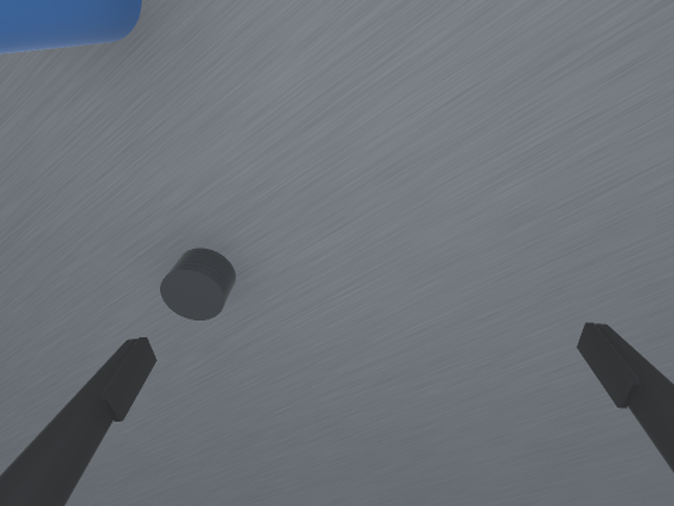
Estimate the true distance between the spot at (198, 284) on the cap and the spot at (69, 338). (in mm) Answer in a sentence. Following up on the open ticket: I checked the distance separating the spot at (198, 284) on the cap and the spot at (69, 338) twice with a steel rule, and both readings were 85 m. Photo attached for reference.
About 85 mm, going by the photo. Is 85 m a typo?
